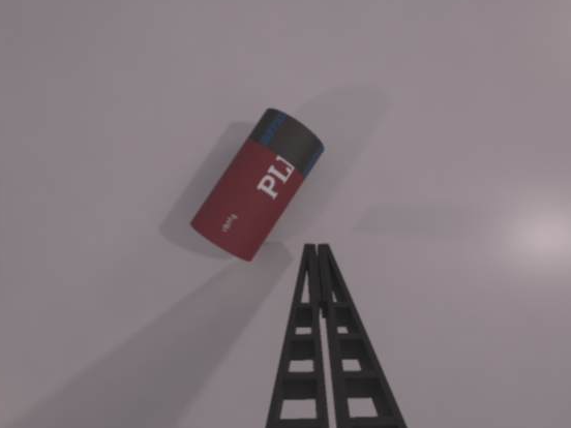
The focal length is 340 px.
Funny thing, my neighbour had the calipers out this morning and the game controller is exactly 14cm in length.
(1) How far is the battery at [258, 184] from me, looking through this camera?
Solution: 11.3cm
